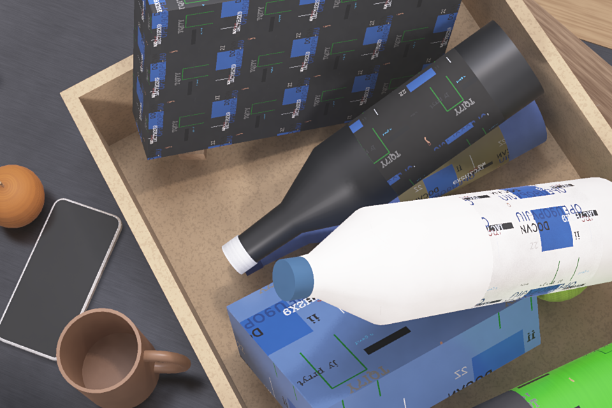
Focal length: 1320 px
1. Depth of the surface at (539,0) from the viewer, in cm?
228.3cm.
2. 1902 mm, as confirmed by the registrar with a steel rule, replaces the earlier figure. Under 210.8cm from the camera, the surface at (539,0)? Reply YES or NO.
YES.
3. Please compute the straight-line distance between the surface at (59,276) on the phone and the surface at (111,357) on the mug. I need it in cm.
7.9cm.
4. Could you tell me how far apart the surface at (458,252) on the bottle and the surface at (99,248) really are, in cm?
35.3cm.
